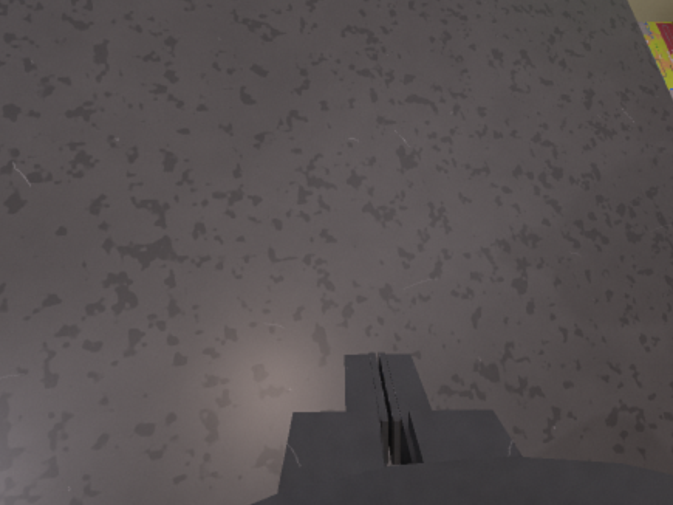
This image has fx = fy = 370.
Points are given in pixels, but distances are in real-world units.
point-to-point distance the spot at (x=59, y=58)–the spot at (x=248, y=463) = 253 mm.
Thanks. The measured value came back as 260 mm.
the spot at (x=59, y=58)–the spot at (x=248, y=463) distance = 260 mm.
